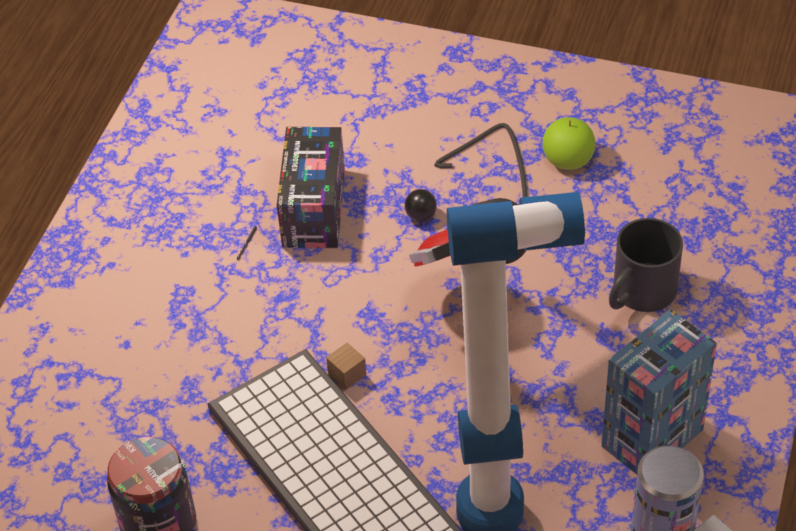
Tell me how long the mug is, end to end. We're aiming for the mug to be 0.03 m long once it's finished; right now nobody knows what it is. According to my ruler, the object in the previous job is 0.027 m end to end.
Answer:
0.11 m
